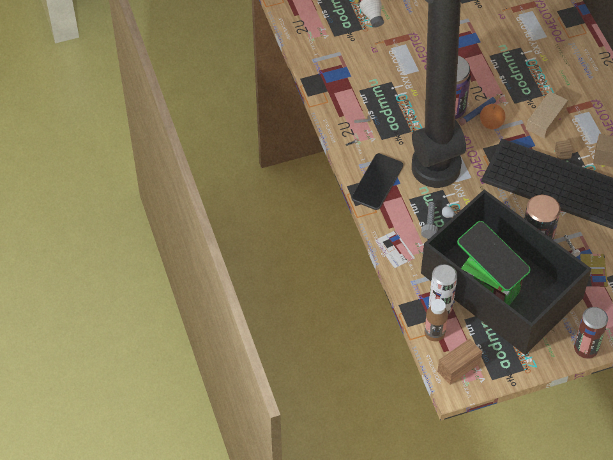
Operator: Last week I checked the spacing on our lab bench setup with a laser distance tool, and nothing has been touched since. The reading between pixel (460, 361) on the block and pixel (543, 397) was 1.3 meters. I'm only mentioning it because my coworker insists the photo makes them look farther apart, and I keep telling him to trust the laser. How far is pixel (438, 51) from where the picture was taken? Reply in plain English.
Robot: 4.53 meters from the camera.
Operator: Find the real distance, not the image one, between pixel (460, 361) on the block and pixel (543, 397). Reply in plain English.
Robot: It's 1.3 meters, as stated.
